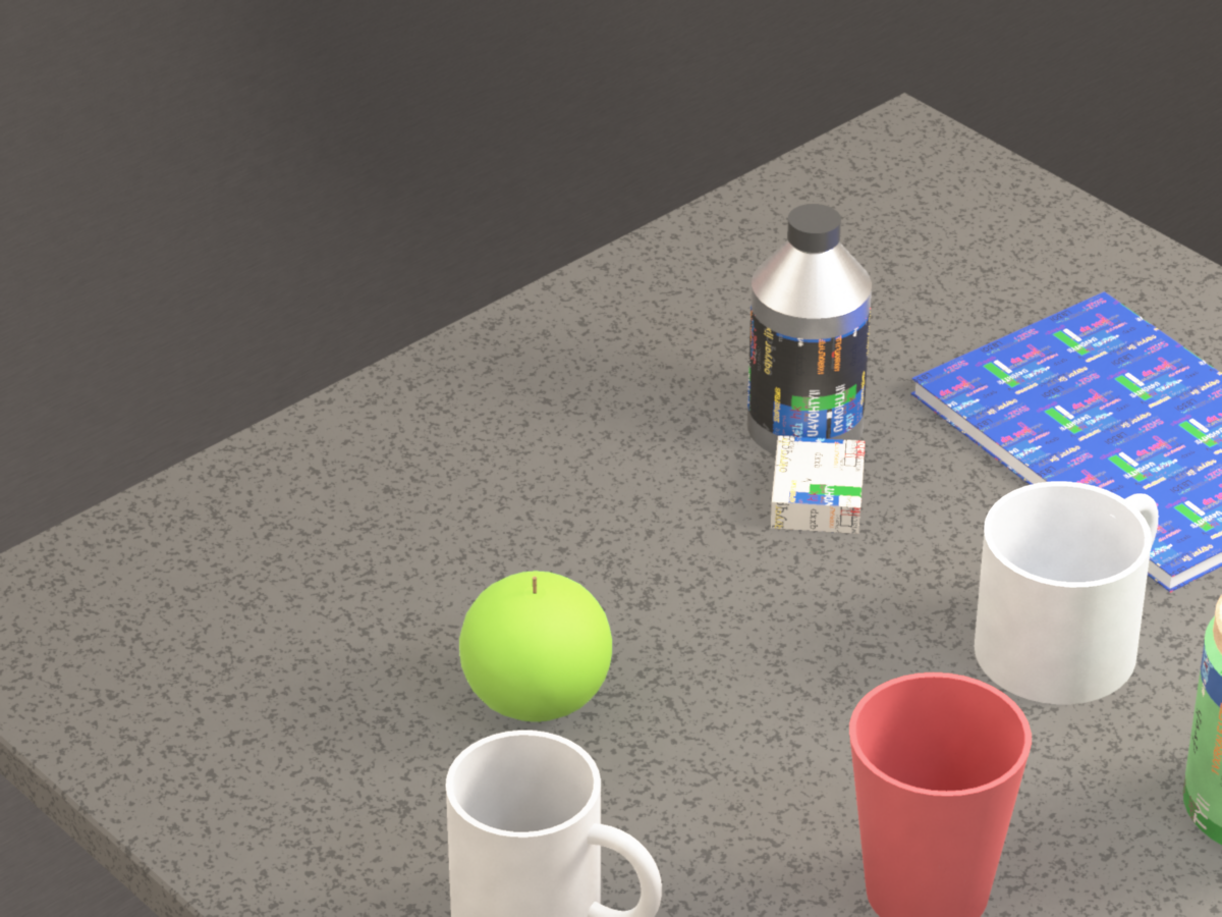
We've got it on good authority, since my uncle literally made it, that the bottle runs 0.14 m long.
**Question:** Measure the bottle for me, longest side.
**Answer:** 0.14 m

